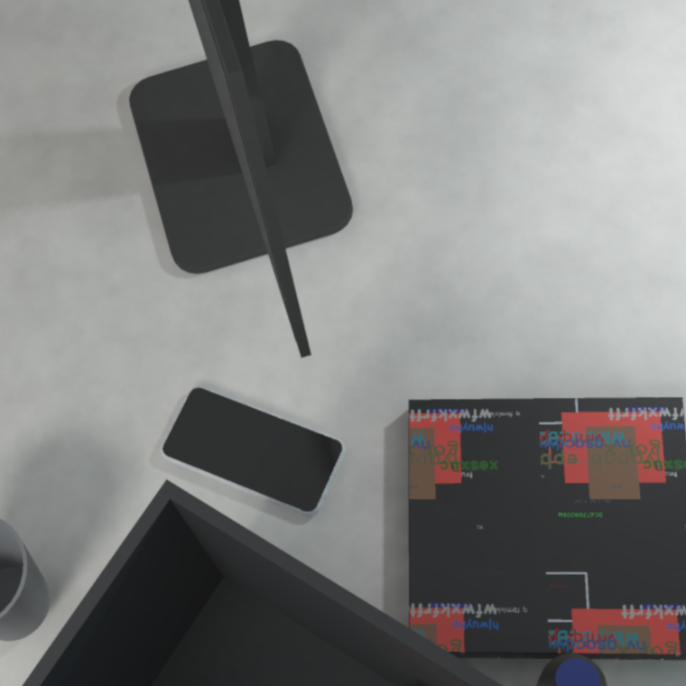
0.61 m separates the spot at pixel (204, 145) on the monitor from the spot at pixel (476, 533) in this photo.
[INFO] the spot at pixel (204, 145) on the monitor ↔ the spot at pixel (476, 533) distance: 0.61 m
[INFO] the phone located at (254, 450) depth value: 1.43 m
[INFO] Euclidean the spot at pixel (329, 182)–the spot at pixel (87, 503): 0.49 m
